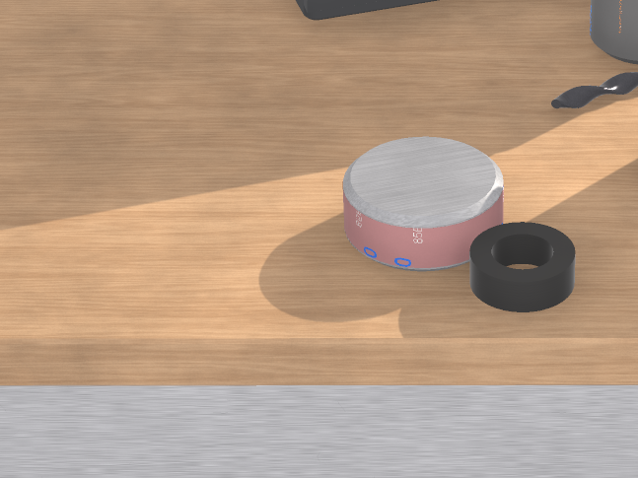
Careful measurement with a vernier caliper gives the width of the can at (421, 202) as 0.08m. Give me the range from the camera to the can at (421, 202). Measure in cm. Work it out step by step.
True size = 8.0 cm (as stated)
Edge pixels: (343, 204), (503, 204)
Size in the image = 503 - 343 = 160 px
Focal length: about 2520 px
Depth = focal length * true size / size in the image = 2520 * 8.0 / 160 = 126.0 cm
